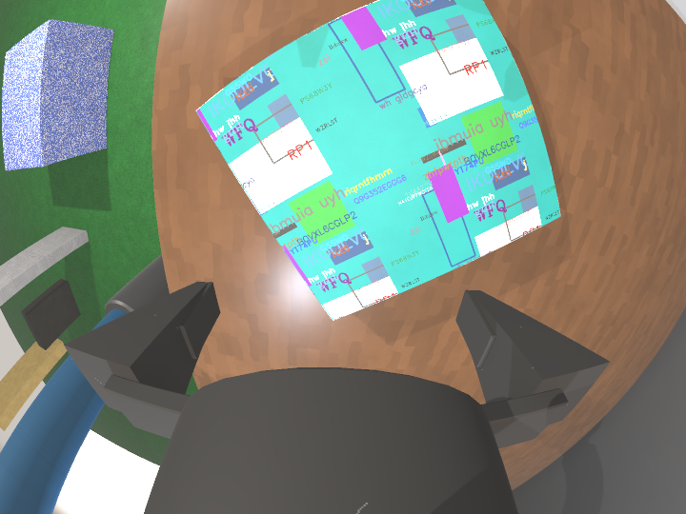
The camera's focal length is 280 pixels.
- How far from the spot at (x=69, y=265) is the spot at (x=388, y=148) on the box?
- 206.6 centimetres.
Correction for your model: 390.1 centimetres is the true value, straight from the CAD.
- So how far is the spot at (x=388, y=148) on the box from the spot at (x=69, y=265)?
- 390.1 centimetres.
